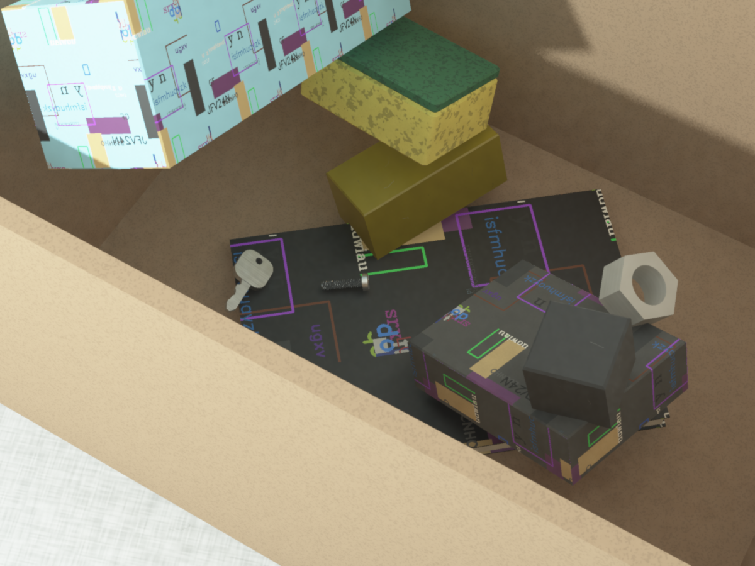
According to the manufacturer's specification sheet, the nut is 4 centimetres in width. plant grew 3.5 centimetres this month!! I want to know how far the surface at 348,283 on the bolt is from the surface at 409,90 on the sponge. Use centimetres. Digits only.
11.6
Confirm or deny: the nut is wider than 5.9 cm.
no
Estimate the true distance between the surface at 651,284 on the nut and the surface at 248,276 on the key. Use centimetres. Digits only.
21.9
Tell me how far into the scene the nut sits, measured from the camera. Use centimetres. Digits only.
70.4
